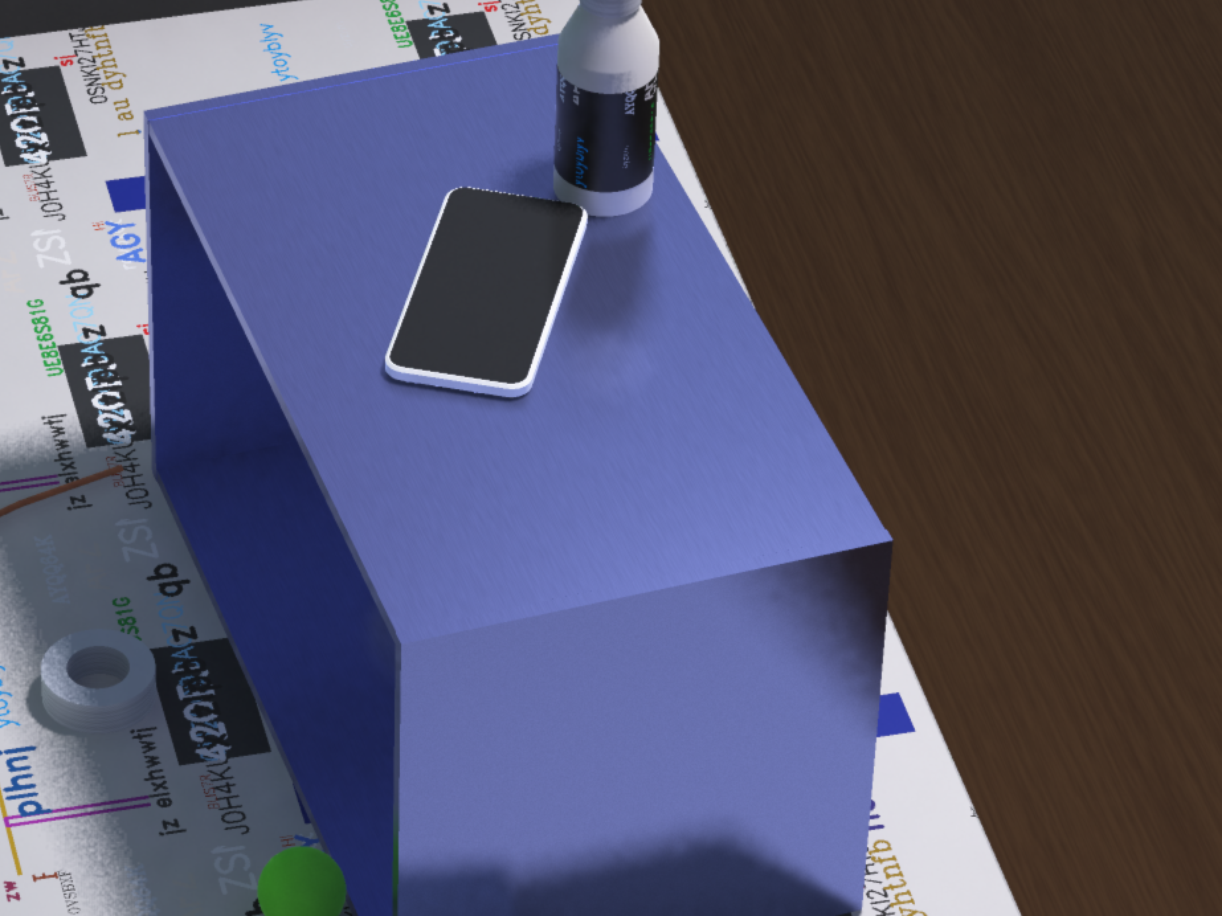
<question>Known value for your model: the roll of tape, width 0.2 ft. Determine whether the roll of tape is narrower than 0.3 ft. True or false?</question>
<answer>True.</answer>
